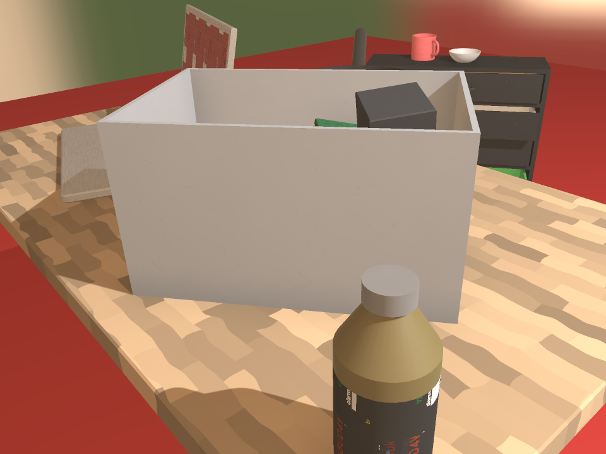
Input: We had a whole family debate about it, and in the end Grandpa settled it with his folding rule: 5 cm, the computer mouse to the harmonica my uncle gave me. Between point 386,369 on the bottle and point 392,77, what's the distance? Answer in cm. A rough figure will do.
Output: approx 38 cm
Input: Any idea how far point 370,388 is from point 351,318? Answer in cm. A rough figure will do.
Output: roughly 4 cm
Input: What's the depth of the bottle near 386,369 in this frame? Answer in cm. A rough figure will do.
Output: The depth is 28 cm.
